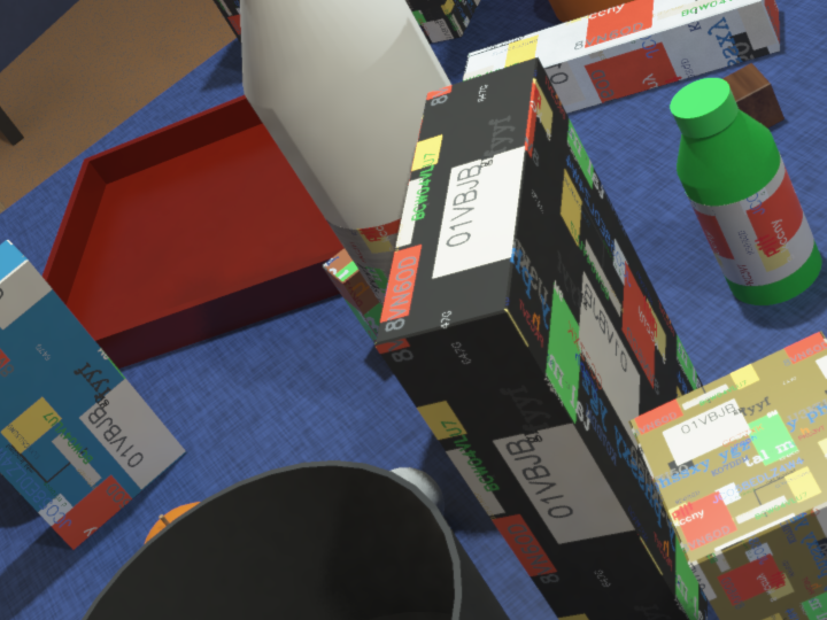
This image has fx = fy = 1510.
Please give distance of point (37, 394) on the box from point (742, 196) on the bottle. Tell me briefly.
Estimated: 410 mm.
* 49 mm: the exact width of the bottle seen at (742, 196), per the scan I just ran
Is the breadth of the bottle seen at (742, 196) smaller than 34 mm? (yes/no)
No
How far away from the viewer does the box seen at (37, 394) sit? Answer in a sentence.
The depth is 879 mm.
